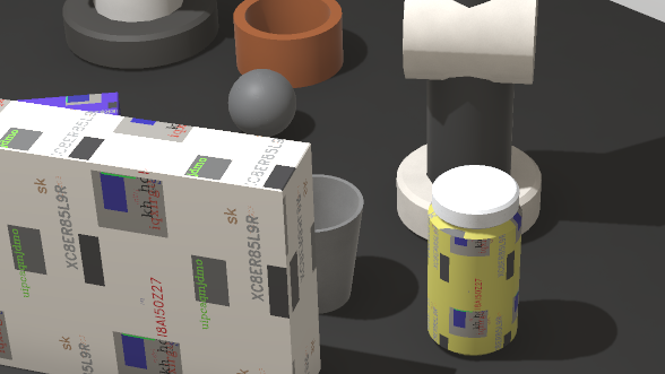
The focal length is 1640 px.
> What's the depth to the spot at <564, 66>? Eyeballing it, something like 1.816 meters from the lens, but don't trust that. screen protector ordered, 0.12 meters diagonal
Roughly 1.459 meters.
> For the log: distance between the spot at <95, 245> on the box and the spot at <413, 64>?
That's roughly 0.271 meters.
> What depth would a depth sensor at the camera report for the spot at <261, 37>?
Maybe 1.419 meters.
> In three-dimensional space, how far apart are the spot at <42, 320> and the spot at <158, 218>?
roughly 0.138 meters
